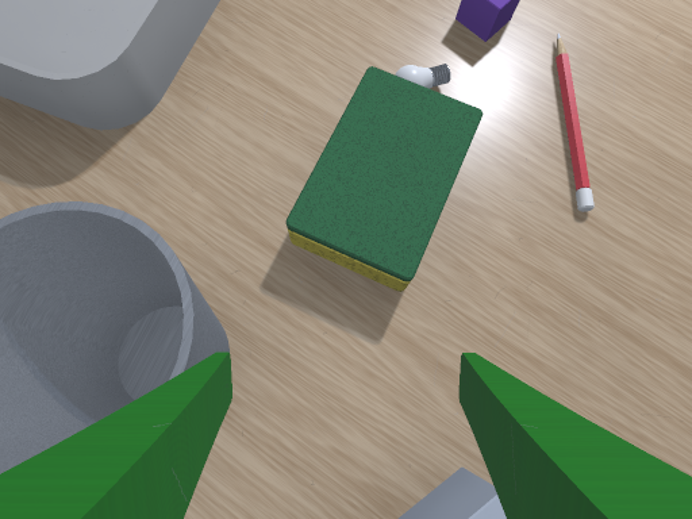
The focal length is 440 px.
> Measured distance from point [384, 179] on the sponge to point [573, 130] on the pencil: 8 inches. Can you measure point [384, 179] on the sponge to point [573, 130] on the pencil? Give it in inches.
8 inches
